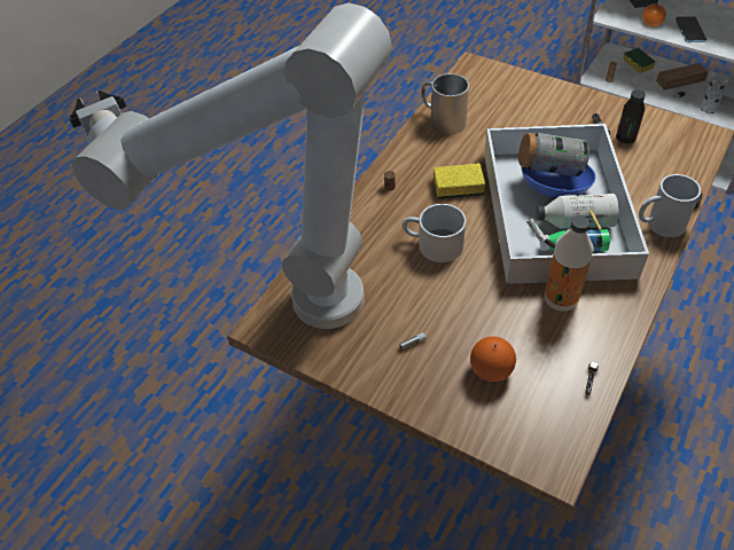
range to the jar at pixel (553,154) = 1.58 m
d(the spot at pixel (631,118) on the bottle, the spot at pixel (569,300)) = 0.52 m
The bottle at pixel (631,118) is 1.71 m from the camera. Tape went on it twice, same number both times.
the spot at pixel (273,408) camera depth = 2.27 m
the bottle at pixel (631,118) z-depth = 1.71 m
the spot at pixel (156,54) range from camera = 3.45 m
